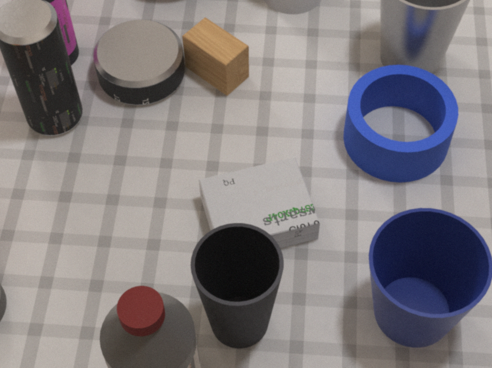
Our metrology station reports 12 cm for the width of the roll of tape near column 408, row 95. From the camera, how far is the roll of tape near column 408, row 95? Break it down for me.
Physical span ~ 12.0 cm (your figure)
Endpoints: (346, 113), (452, 134)
Apparent span = sqrt((452 - 346)**2 + (134 - 113)**2) = 108 px
Focal length ~ 880 px
Depth = focal length * physical span / apparent span = 880 * 12.0 / 108 = 97.8 cm
